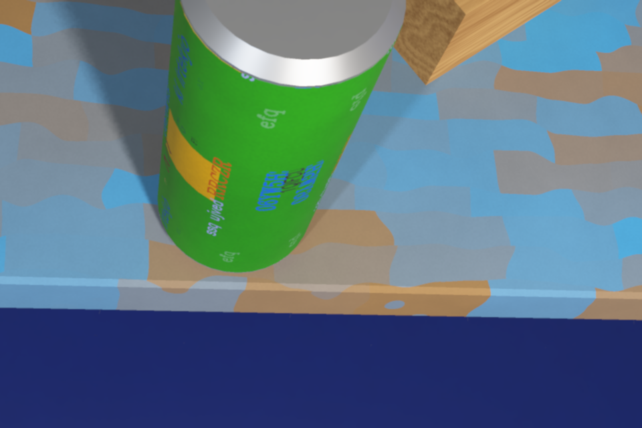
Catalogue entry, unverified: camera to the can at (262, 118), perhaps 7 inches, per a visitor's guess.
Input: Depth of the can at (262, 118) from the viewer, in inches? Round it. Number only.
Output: 9
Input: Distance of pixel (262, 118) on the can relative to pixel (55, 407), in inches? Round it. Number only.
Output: 37
